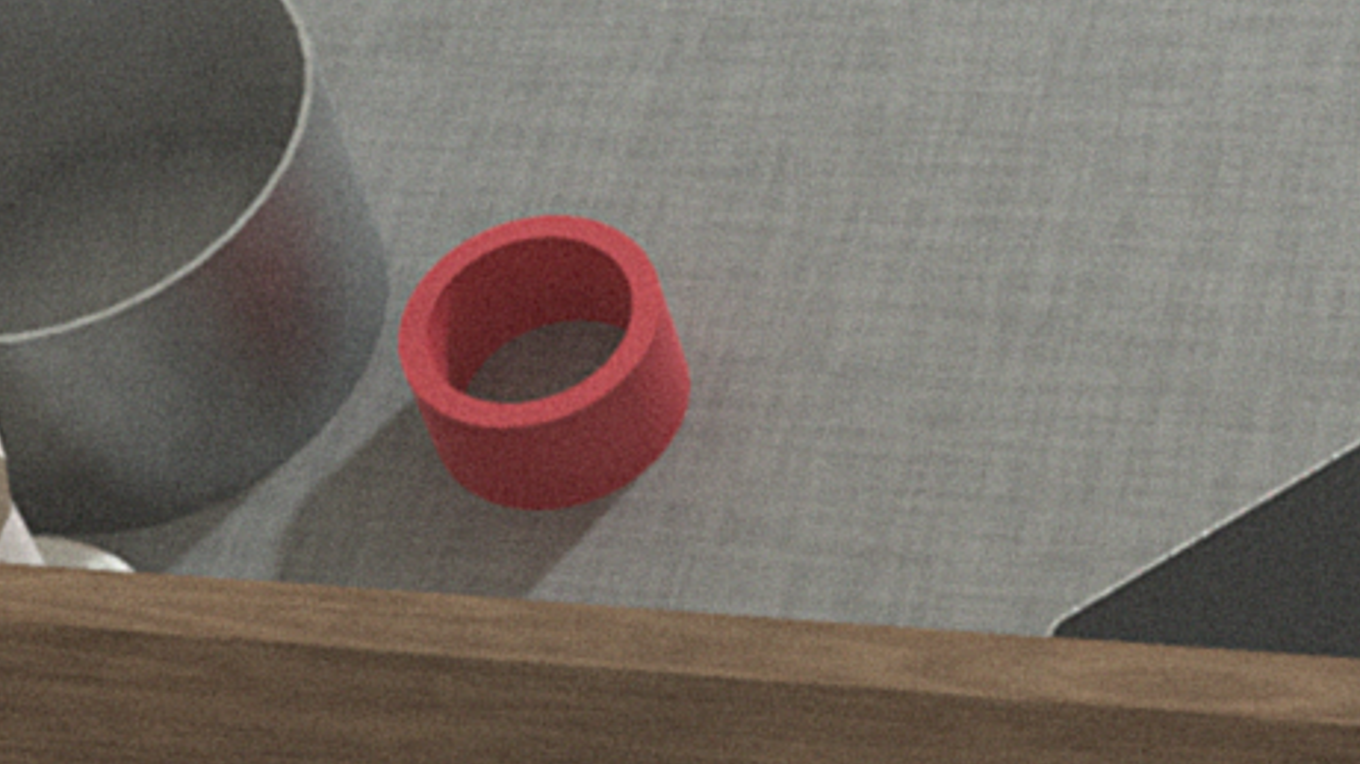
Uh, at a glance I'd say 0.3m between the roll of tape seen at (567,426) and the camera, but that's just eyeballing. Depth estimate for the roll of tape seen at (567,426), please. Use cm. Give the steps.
Real size ≈ 9.3 cm
Edge pixels: (420, 407), (670, 319)
Size in pixels = √((670 − 420)² + (407 − 319)²) = 265 px
Focal length ≈ 4210 px
Depth = focal length × real size / size in pixels = 4210 × 9.3 / 265 = 147.7 cm
